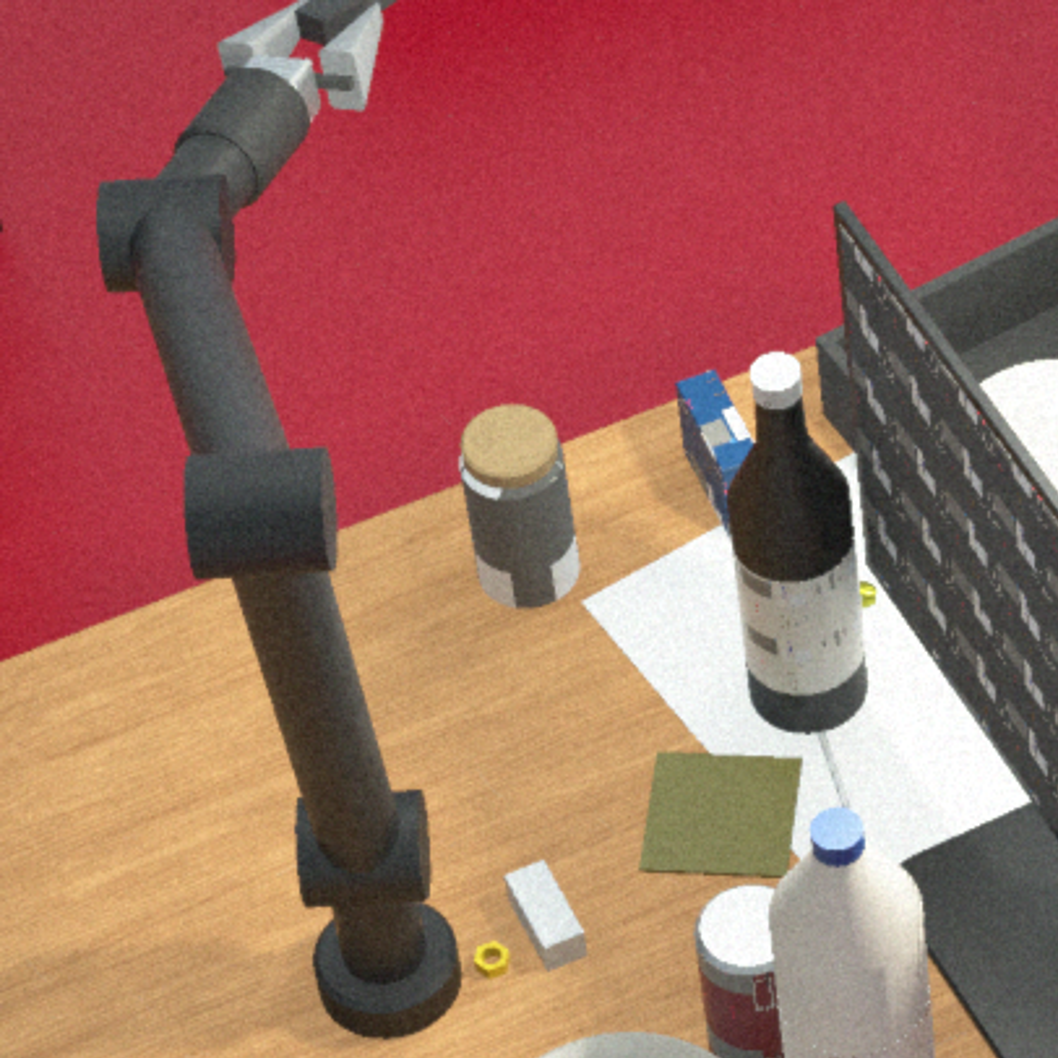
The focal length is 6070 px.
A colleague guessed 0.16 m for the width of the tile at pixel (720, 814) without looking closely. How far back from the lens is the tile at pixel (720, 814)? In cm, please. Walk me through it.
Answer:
True span: about 9.0 cm
Endpoints: (649, 811), (793, 818)
Span in pixels = sqrt((793 - 649)^2 + (818 - 811)^2) = 144 px
Depth = focal length * true span / span in pixels = 6070 * 9.0 / 144 = 379.4 cm
